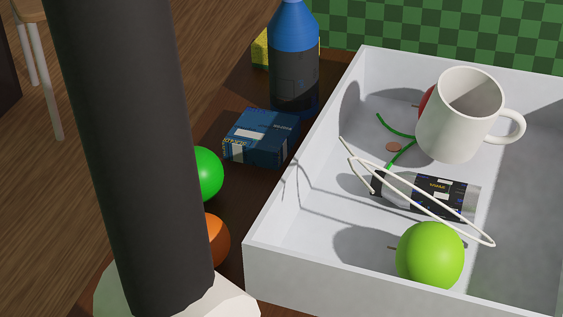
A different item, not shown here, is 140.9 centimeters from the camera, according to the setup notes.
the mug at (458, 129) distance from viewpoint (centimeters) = 82.5
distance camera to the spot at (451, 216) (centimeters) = 84.1
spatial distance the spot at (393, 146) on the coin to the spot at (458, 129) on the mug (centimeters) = 14.8
